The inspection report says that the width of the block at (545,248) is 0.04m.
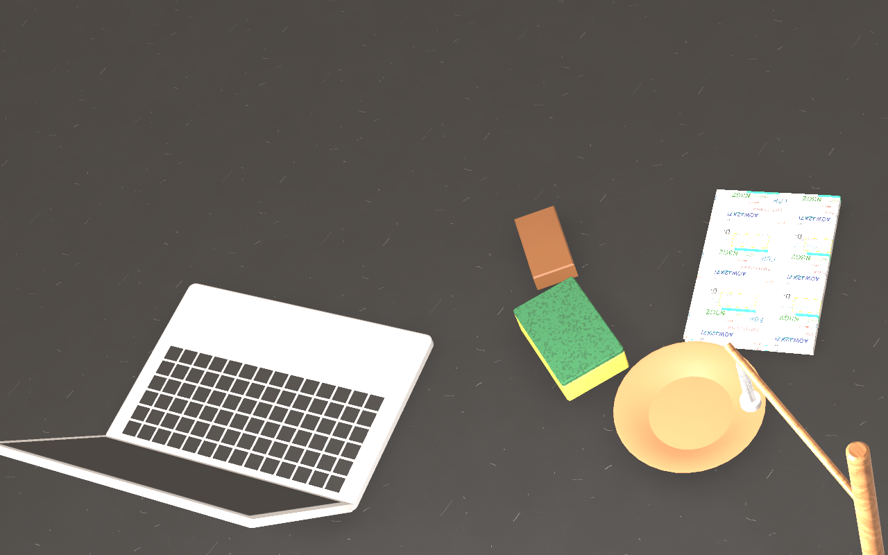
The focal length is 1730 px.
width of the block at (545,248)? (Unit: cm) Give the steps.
True size: about 4.0 cm (given)
There's nothing to calculate: the width is 4.0 cm.
